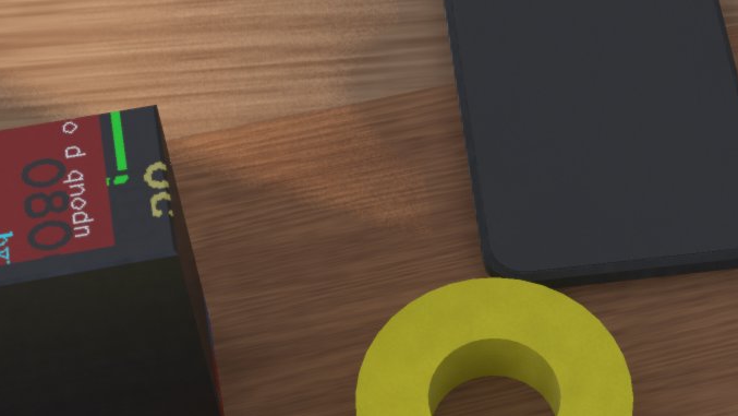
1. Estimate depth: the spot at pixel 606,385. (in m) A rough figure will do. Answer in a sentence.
The spot at pixel 606,385 sits about 0.44m away.
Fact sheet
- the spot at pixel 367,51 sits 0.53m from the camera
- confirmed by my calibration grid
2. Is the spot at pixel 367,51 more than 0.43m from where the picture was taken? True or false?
True
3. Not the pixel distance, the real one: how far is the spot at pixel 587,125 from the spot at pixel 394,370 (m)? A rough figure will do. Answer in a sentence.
I get 0.1m.
